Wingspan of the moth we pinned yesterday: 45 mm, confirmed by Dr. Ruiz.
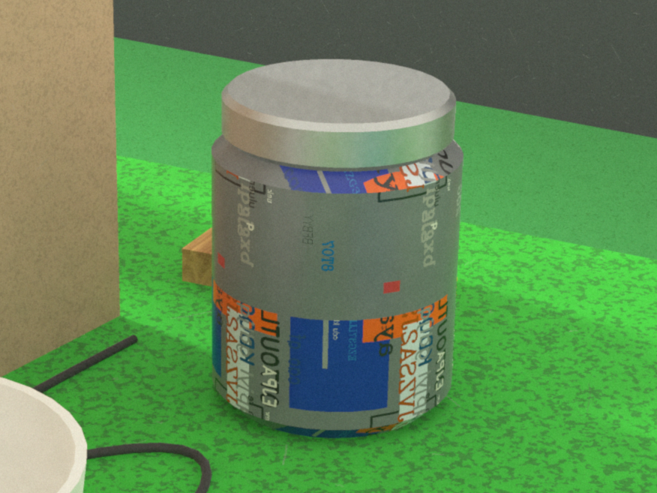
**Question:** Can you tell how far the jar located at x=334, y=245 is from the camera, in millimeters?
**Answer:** Around 540 mm

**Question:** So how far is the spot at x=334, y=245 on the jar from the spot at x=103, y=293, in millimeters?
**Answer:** Around 134 mm

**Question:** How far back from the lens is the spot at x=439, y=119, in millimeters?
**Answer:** Around 546 mm

